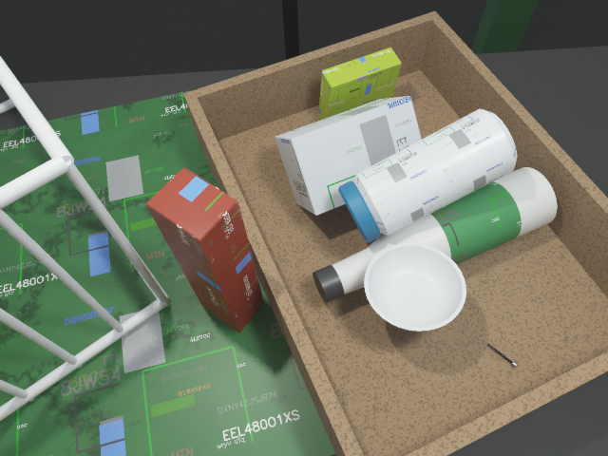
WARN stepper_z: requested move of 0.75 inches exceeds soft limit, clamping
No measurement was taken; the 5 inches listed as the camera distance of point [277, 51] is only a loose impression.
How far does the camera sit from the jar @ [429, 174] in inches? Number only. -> 15.7
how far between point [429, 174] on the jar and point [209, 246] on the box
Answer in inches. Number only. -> 7.5
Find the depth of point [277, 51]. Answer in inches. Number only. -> 77.7
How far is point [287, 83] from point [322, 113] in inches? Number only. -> 2.1
